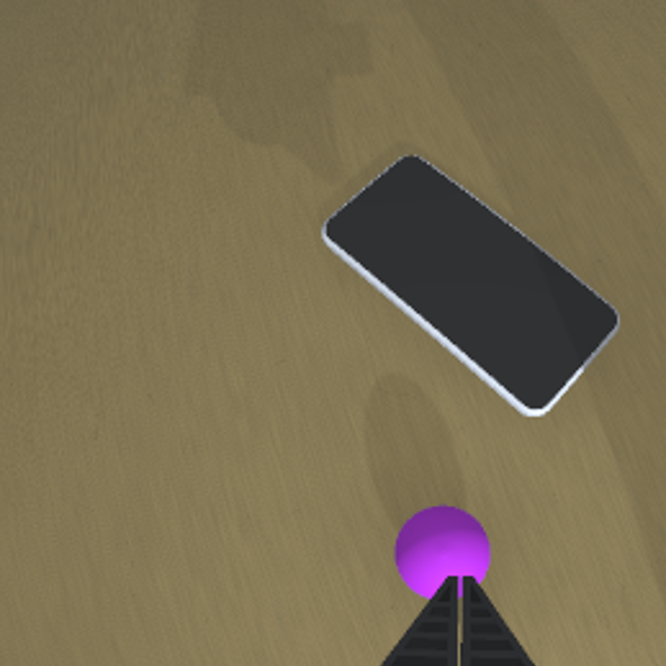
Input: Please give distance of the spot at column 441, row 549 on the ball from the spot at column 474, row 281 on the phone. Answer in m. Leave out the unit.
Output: 0.132
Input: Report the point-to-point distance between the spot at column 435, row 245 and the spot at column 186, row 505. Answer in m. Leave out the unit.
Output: 0.177
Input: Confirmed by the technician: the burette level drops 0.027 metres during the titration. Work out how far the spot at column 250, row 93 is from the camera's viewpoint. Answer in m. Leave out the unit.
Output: 0.364
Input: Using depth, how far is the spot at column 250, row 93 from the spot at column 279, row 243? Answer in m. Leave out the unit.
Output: 0.118
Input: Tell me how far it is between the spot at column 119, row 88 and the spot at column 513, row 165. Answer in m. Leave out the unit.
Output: 0.278
